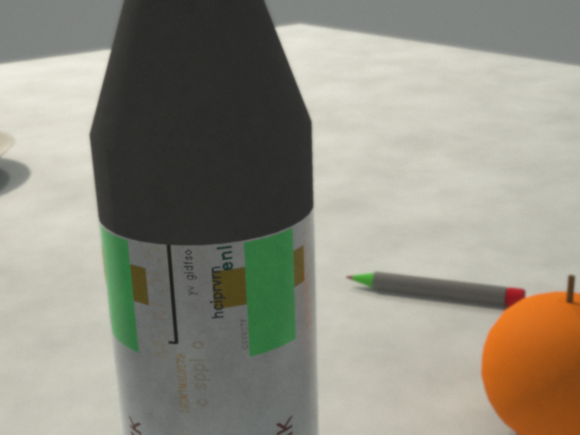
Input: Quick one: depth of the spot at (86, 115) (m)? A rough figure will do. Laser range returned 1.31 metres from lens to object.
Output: 1.31 metres
